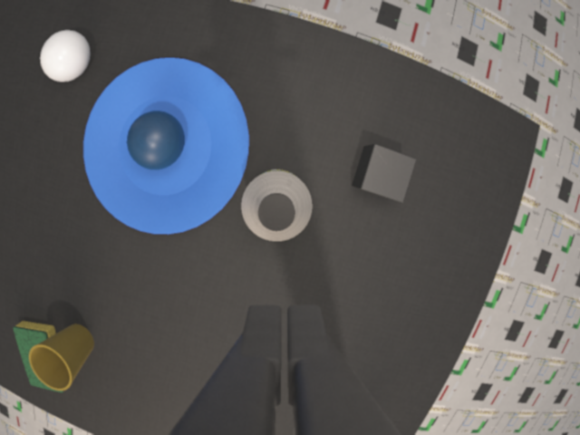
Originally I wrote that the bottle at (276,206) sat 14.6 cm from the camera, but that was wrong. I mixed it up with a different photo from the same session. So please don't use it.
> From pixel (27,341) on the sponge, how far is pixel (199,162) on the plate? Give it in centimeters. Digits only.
38.9
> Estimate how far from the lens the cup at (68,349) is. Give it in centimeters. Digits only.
36.8
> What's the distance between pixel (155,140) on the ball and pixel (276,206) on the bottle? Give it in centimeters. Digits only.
15.5
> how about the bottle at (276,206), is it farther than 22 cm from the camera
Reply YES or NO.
YES
